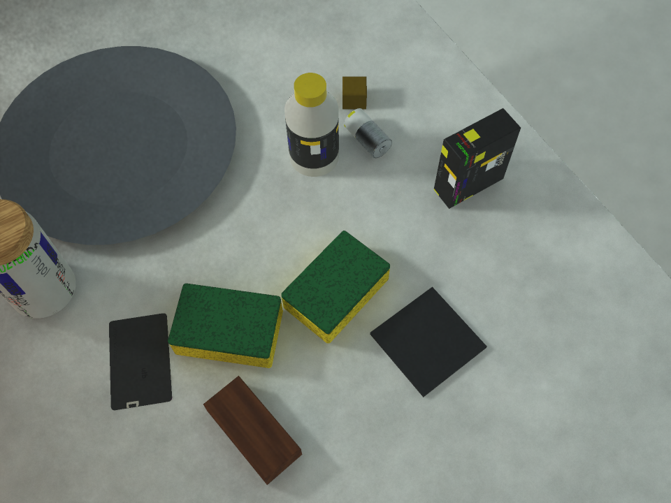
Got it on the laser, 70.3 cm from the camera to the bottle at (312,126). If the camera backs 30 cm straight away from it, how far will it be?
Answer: 100.3 cm
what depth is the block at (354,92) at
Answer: 79.2 cm
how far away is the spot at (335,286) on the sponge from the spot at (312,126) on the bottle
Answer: 15.2 cm
